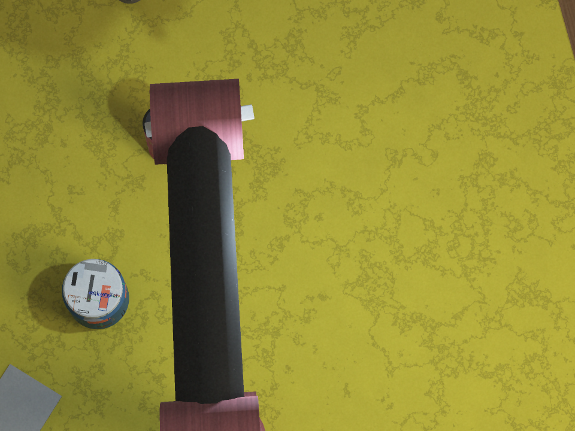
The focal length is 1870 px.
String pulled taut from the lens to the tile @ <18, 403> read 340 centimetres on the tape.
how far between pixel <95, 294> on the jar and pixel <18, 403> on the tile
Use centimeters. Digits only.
26
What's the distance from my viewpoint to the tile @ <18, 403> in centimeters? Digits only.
340
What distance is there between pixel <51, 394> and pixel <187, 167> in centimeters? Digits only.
89
